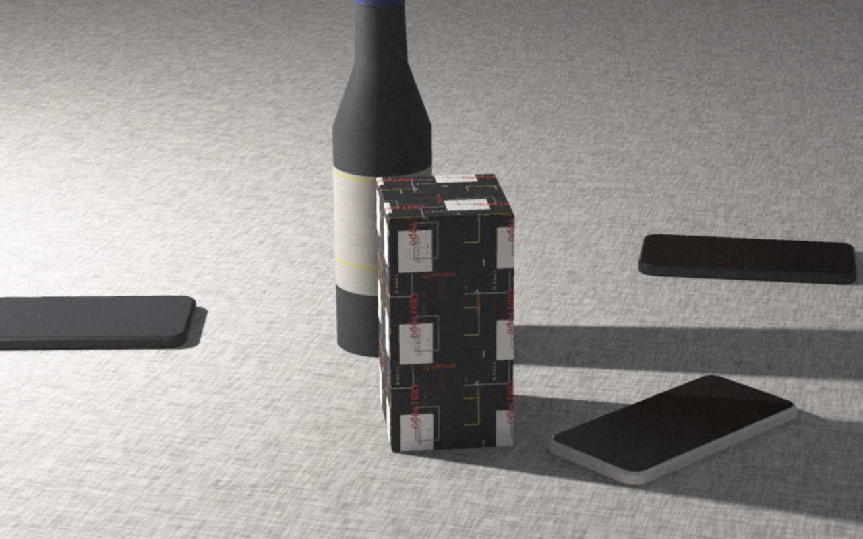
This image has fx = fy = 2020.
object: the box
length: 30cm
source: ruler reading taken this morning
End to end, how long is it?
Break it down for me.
Real span ≈ 30.0 cm (given)
So the length is 30.0 cm.
